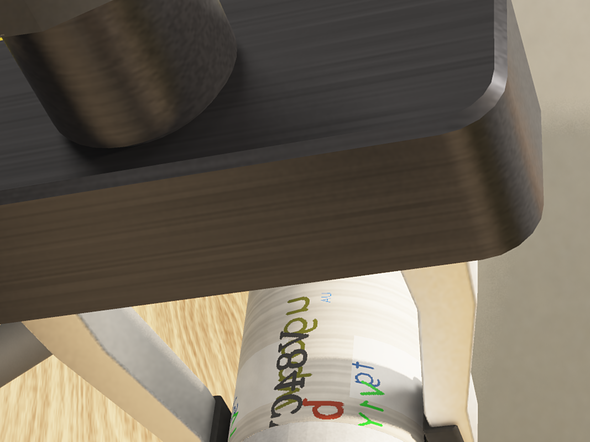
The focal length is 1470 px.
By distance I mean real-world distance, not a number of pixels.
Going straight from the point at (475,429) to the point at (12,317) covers 13 cm.
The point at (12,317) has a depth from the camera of 34 cm.
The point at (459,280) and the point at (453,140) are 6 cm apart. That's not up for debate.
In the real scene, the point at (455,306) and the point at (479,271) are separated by 219 cm, point to point.
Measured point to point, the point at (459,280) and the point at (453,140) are 6 cm apart.
